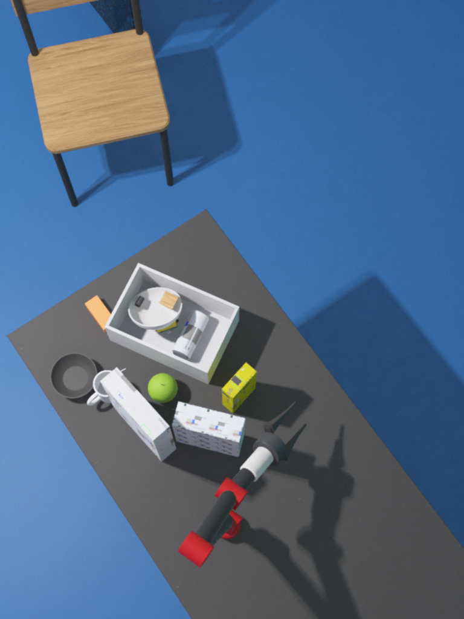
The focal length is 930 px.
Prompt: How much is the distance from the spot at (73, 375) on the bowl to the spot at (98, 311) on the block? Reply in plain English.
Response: The distance from the spot at (73, 375) on the bowl to the spot at (98, 311) on the block is 0.6 feet.

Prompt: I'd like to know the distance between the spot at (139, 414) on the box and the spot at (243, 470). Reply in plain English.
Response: Taking depth into account, the spot at (139, 414) on the box and the spot at (243, 470) are 0.9 feet apart.

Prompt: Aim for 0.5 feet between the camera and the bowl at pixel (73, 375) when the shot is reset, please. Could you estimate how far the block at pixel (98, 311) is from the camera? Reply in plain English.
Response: The block at pixel (98, 311) sits 8.5 feet from the camera.

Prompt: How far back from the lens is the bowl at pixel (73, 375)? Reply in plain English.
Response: The camera sees the bowl at pixel (73, 375) at a depth of 8.3 feet.

